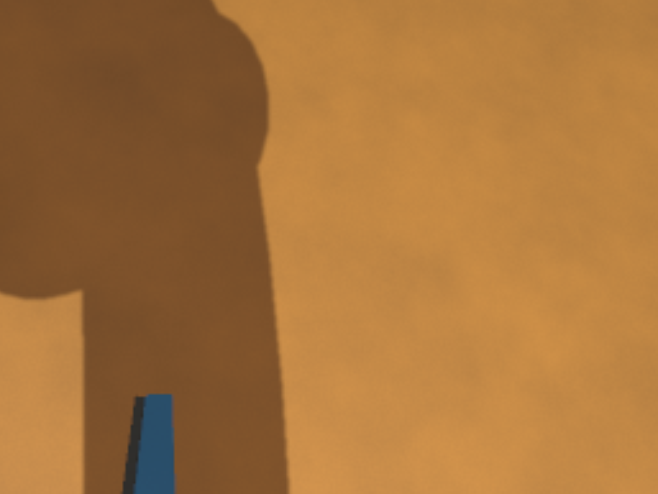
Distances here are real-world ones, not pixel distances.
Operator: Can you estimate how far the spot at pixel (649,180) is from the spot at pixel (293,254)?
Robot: 16.1 cm
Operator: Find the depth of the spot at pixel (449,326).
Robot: 29.5 cm
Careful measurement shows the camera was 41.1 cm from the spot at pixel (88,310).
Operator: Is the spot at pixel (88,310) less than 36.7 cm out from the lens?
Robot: no
